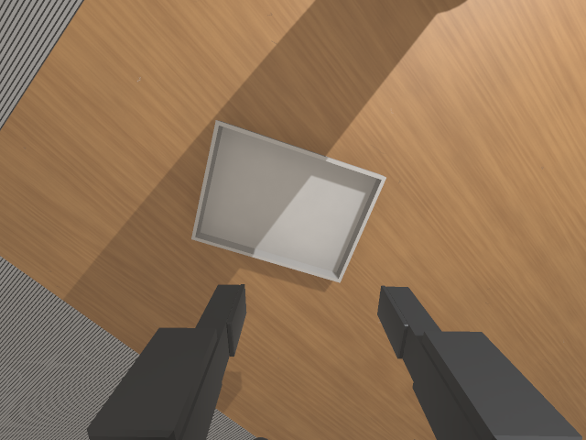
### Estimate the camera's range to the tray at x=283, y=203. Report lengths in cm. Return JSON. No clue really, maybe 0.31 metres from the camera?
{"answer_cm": 24.1}

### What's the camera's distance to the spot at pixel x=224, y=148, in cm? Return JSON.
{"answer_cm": 22.6}

